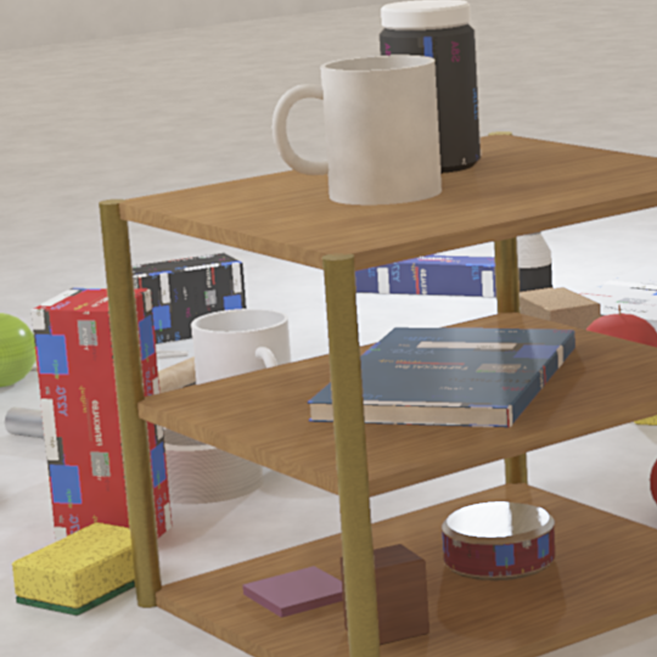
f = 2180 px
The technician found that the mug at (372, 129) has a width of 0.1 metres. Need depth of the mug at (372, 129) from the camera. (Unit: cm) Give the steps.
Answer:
Physical size = 10.0 cm (from the question)
Endpoints: (273, 136), (437, 127)
Size in the image = sqrt((437 - 273)^2 + (136 - 127)^2) = 164 px
Depth = focal length * physical size / size in the image = 2180 * 10.0 / 164 = 132.9 cm
